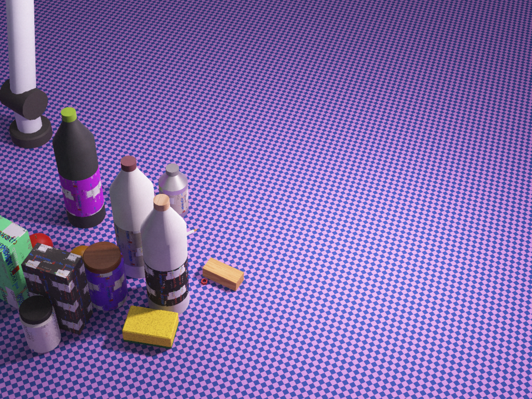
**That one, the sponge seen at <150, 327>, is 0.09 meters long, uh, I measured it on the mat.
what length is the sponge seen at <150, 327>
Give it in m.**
0.09 meters

